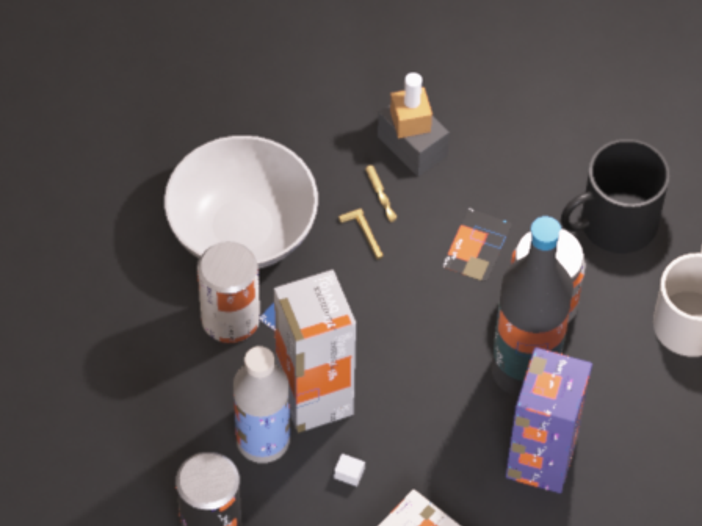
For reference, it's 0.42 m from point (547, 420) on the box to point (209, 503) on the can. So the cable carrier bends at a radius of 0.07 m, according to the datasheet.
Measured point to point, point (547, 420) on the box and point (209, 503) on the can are 0.42 m apart.
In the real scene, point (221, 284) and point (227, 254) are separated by 0.04 m, point to point.
